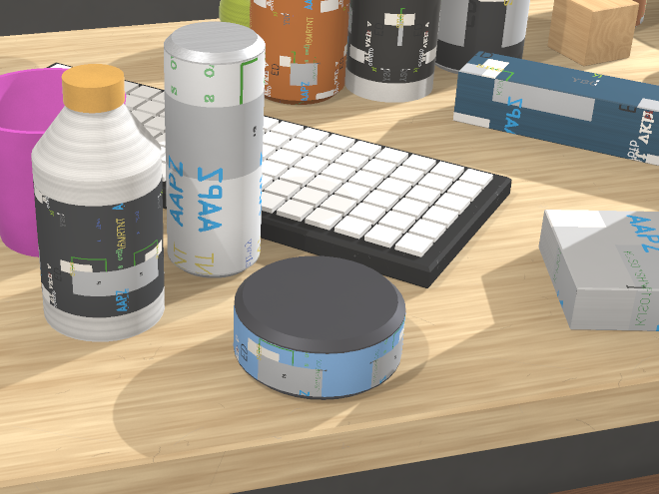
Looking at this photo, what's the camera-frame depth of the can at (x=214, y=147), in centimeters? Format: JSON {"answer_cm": 64.2}
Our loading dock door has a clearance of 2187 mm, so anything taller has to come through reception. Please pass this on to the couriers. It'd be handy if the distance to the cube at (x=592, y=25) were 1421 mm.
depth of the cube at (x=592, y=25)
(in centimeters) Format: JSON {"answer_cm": 96.6}
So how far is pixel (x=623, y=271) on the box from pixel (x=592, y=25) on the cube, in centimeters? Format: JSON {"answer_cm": 35.6}
